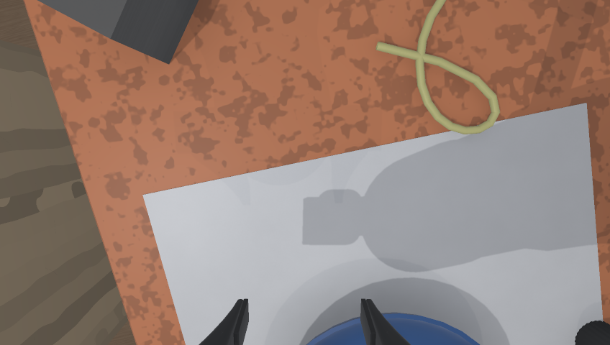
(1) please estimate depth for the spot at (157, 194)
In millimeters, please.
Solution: Roughly 230 mm.
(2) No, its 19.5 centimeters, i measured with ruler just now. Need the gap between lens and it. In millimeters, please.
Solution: From what you told me, 195 mm.
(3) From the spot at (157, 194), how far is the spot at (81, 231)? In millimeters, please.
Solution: It comes to 538 mm.
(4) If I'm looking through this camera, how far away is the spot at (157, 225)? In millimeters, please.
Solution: It's 198 mm away.
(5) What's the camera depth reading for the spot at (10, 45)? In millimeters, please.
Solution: It's 550 mm away.
